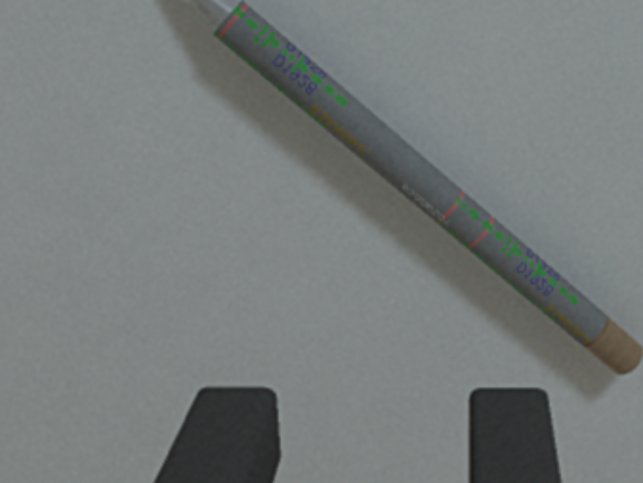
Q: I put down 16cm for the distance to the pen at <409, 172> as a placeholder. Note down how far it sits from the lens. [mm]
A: About 187 mm
